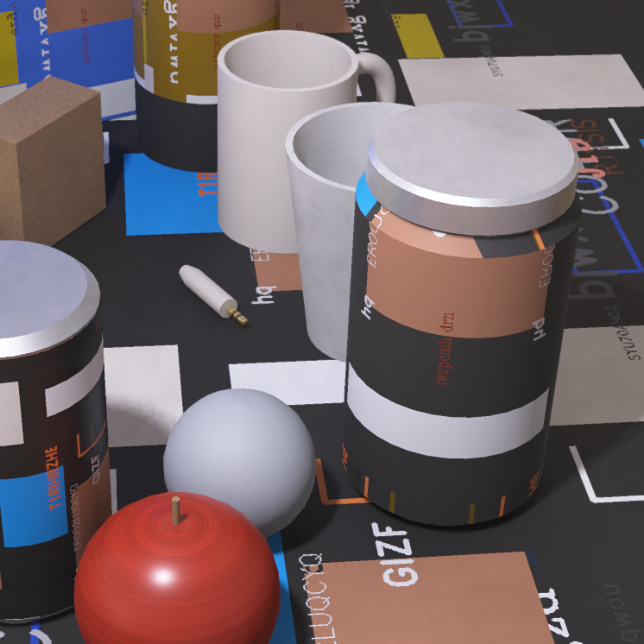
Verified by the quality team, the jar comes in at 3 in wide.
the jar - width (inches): 3
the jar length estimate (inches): 6
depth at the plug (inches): 27
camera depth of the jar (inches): 21
